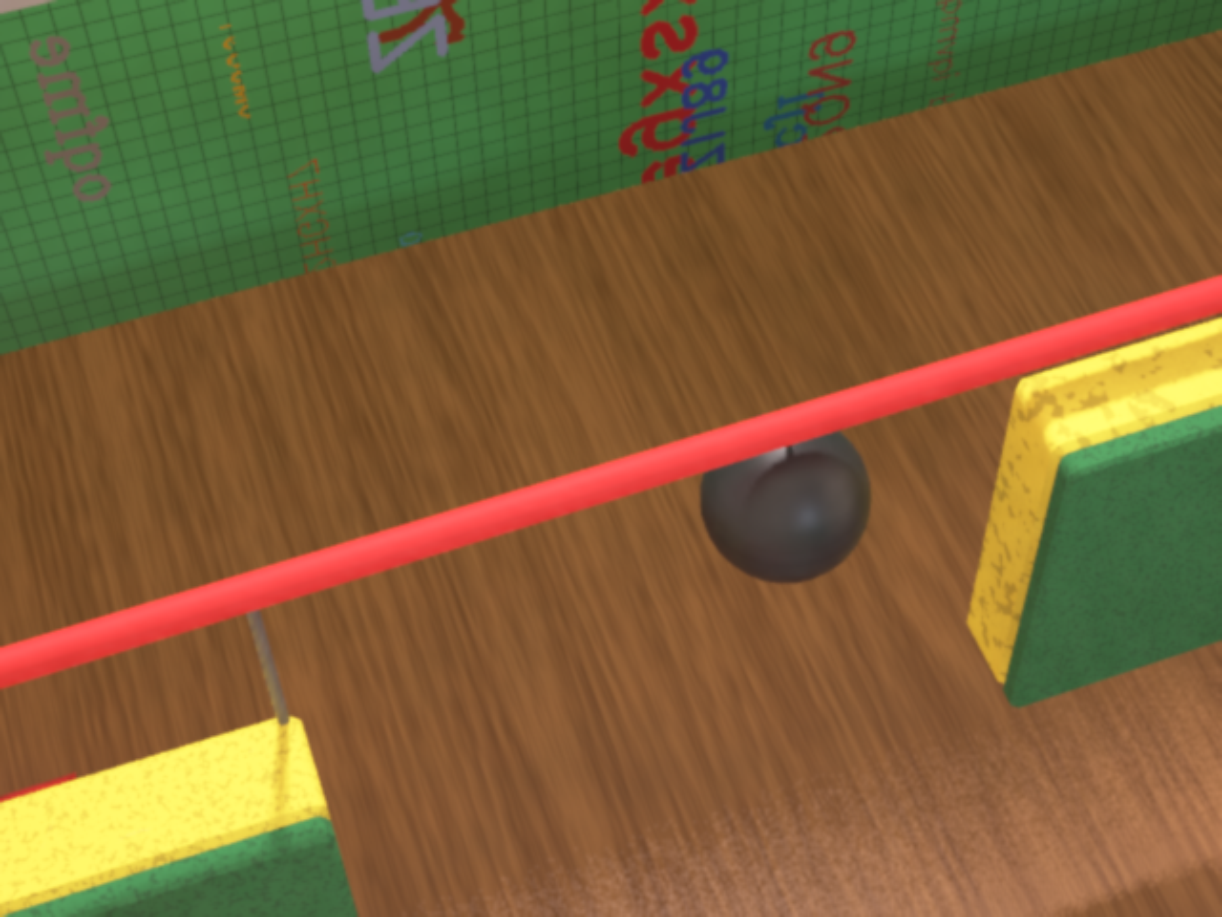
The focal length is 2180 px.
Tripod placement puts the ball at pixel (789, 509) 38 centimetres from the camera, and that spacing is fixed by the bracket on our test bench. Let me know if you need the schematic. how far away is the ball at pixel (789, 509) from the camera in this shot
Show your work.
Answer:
Distance = 38.0 cm, as given
Answer: 38.0 cm
